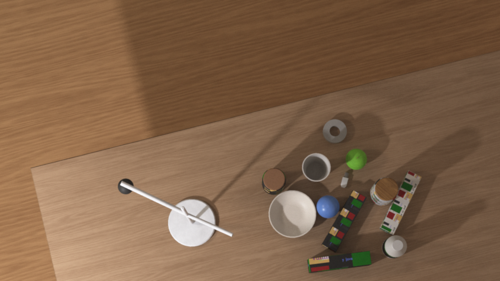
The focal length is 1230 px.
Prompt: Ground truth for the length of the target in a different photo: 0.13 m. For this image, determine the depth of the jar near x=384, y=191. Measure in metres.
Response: 3.5

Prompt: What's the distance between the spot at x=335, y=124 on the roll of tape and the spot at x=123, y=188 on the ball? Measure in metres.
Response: 0.7

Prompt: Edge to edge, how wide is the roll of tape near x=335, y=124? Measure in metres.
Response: 0.07

